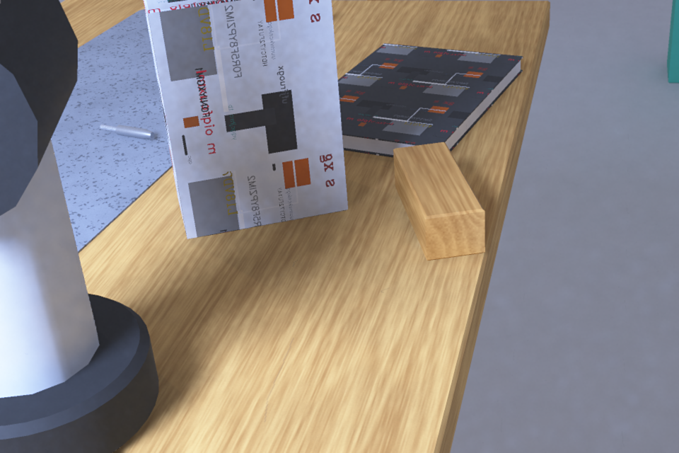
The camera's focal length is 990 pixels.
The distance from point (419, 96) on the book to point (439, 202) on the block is 0.205 m.
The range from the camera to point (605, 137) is 2.535 m.
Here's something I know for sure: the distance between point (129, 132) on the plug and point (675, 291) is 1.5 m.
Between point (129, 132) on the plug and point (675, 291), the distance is 1.5 m.
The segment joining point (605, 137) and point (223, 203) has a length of 2.188 m.
